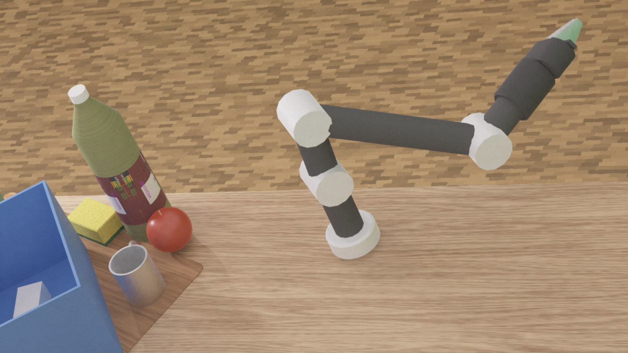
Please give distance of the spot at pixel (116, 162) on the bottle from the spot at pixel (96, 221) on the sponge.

around 0.18 meters

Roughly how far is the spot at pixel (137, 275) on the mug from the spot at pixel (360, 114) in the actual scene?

around 0.48 meters

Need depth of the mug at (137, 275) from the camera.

around 2.84 meters

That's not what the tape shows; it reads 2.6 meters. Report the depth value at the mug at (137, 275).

2.6 meters

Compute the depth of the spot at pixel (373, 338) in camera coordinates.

around 2.43 meters

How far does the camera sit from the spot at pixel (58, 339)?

around 2.52 meters

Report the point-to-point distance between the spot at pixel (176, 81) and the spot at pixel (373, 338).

around 1.99 meters

